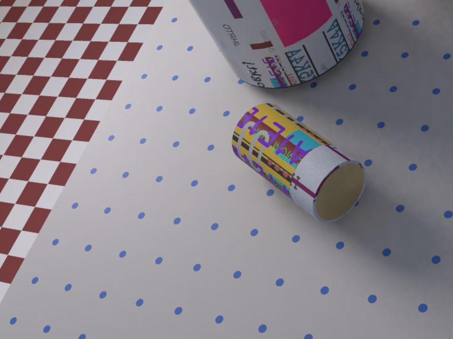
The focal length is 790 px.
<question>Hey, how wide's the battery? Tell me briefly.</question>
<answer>Looks like 2.5 centimetres.</answer>
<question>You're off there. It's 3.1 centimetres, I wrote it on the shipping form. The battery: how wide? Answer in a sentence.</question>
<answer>No need to estimate: it's 3.1 centimetres.</answer>
